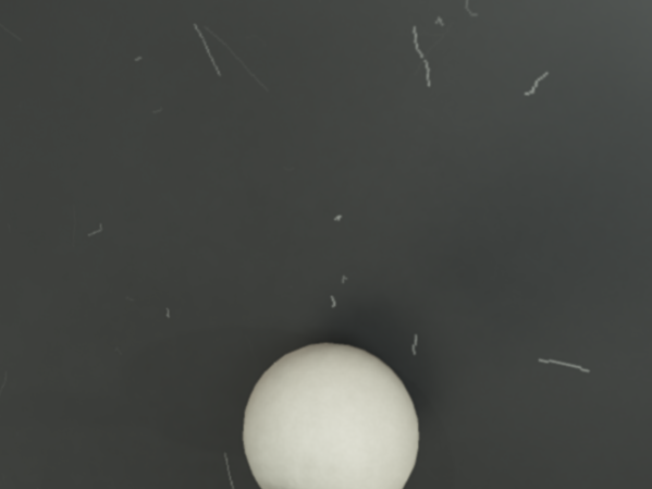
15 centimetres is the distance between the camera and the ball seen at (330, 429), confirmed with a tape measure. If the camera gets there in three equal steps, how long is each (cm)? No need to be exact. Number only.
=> 5
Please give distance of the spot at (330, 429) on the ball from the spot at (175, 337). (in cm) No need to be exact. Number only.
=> 8
